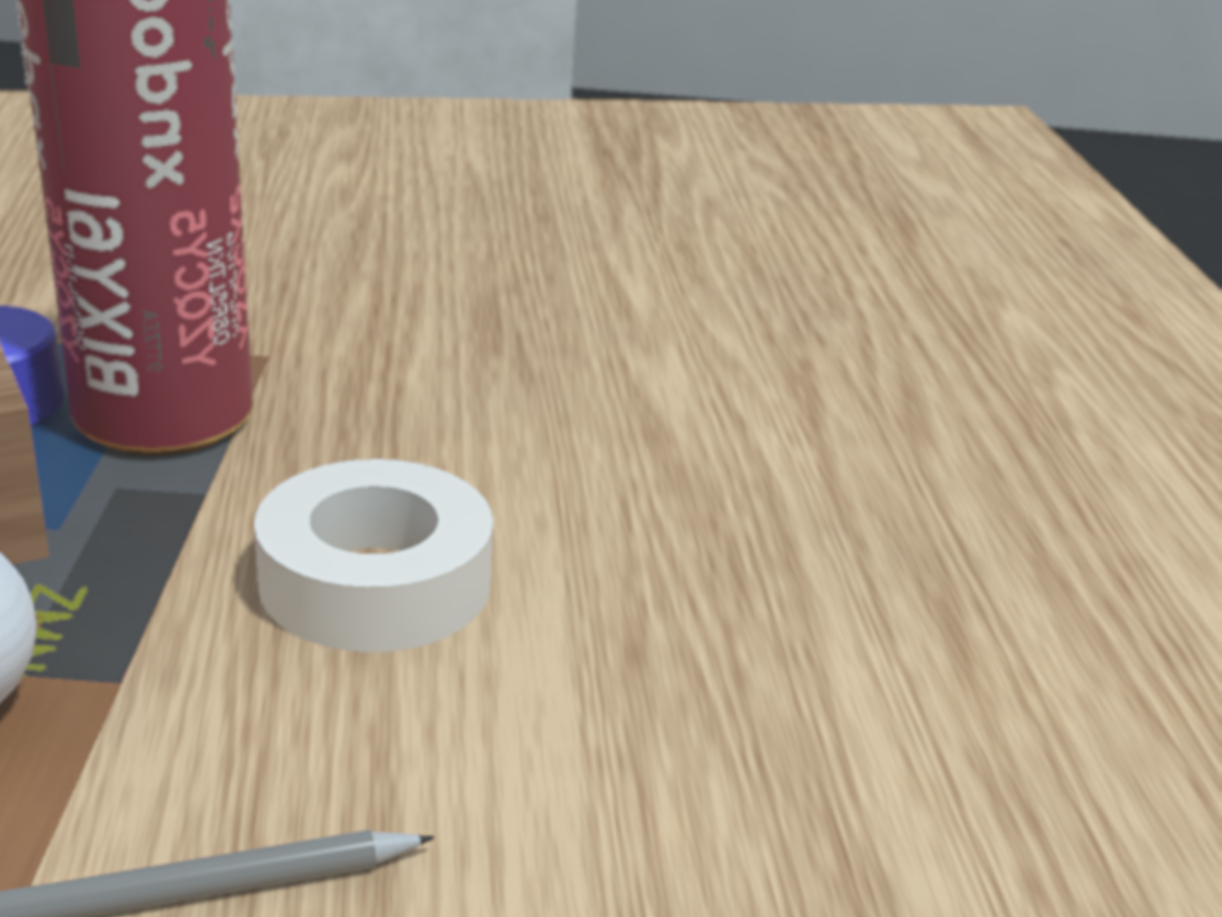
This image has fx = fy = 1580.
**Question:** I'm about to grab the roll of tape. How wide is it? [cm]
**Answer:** ~5.6 centimetres

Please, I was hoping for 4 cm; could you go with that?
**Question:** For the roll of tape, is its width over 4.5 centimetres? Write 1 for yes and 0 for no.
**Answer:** 1

